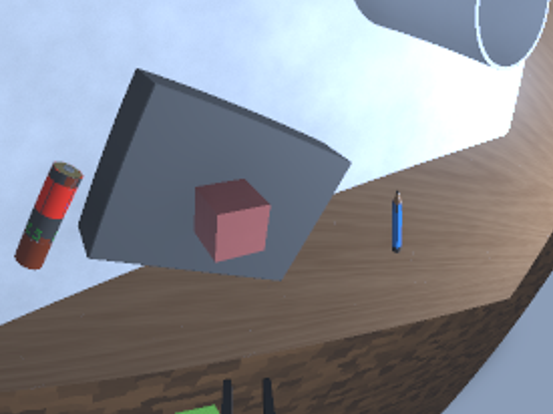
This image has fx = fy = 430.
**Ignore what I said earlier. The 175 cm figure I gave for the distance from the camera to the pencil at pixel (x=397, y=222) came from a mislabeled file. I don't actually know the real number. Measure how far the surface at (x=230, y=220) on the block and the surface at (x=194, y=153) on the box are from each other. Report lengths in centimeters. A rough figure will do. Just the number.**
4

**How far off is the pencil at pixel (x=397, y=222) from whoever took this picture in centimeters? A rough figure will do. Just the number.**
45

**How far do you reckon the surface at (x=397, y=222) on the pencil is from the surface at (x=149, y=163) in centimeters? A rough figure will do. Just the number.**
30

